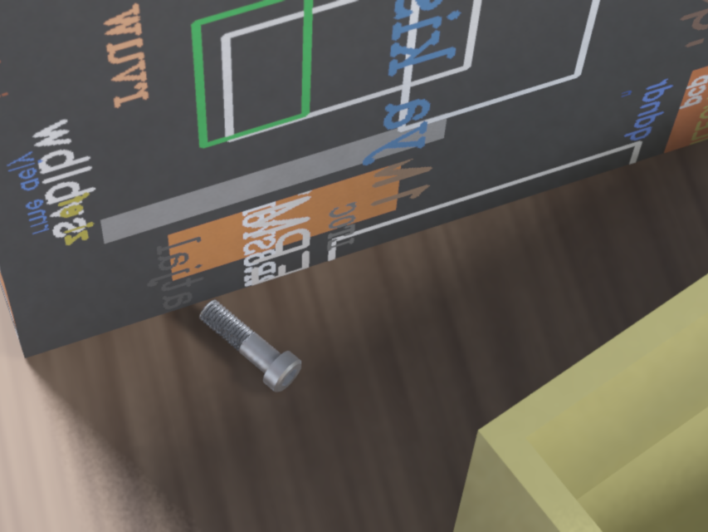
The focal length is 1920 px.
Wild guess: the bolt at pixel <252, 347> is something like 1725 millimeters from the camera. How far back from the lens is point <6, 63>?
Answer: 341 millimeters.
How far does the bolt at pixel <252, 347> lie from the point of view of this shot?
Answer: 439 millimeters.
